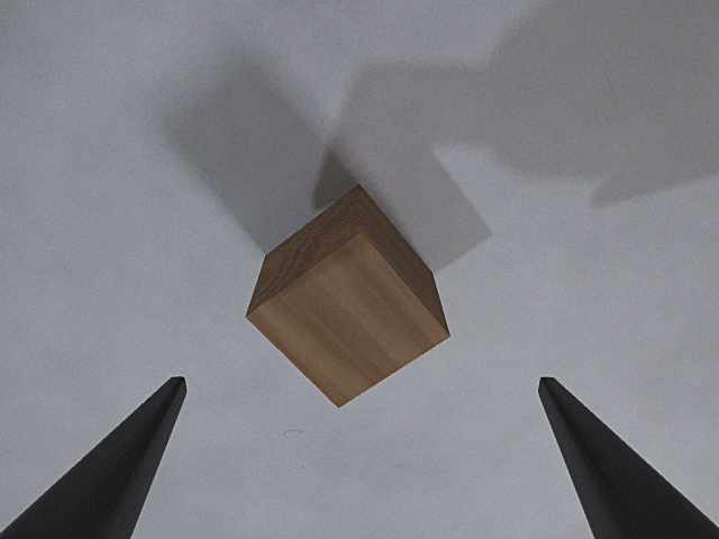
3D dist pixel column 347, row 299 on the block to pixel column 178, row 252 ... 6.7 centimetres.
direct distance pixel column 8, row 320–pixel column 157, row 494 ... 8.9 centimetres.
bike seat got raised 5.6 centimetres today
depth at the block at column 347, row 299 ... 14.8 centimetres.
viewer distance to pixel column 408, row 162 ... 17.2 centimetres.
